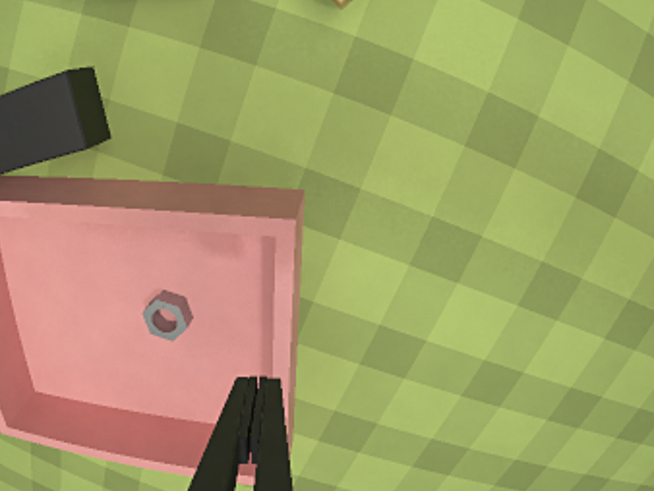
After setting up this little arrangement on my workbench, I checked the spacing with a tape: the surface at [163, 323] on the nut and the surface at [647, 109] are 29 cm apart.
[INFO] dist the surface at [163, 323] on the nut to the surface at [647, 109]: 29 cm
